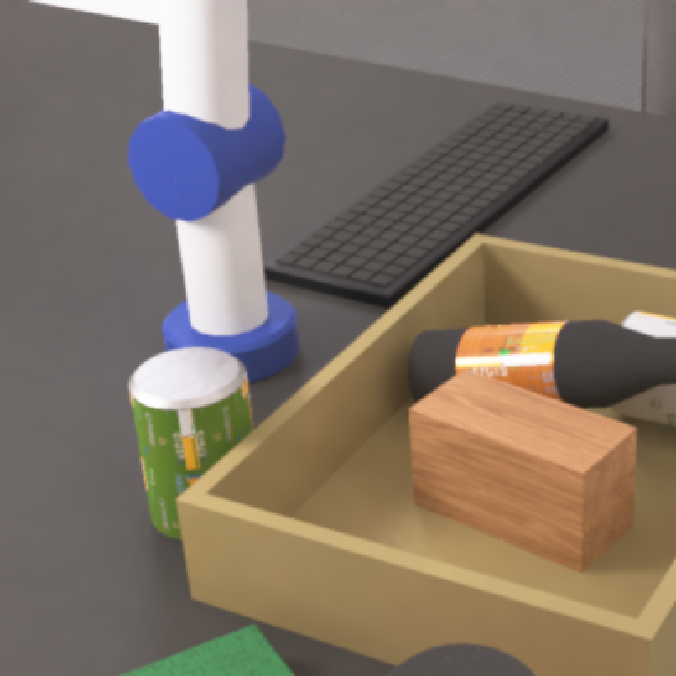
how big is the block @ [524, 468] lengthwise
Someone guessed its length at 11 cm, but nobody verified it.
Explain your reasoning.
Depth ≈ 97.7 cm
Opposite edges: (410, 432), (632, 508)
Size in pixels = √((632 − 410)² + (508 − 432)²) = 235 px
Focal length ≈ 1530 px
Physical size = depth × size in pixels / focal length = 97.7 × 235 / 1530 = 15.0 cm
